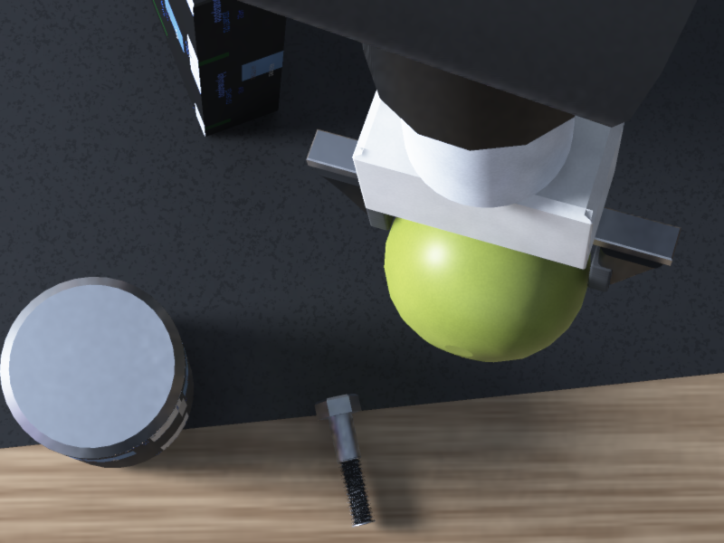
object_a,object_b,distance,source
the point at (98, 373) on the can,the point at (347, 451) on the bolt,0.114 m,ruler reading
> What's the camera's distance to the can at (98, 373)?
0.431 m
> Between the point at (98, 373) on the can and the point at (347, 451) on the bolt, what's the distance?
0.114 m
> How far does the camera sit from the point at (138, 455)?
0.468 m
